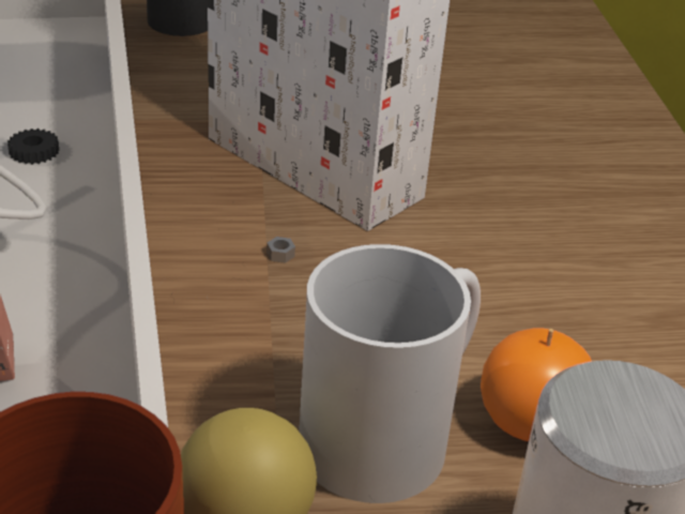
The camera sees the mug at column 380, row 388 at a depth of 52.8 centimetres.
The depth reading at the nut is 72.9 centimetres.
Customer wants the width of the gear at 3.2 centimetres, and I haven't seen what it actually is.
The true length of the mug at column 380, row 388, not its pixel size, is 13 centimetres.
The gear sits 80.2 centimetres from the camera.
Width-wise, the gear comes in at 3.4 centimetres.
